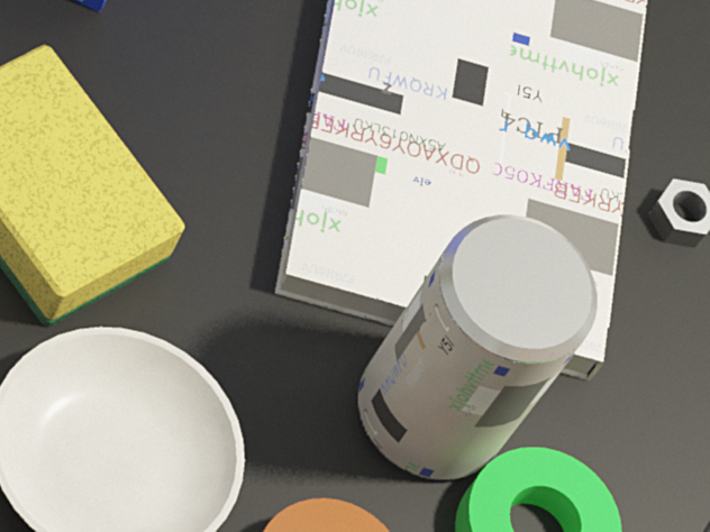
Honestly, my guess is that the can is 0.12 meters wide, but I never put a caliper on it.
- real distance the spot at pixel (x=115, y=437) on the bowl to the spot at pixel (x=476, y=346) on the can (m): 0.16
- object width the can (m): 0.06
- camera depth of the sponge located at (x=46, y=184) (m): 1.35
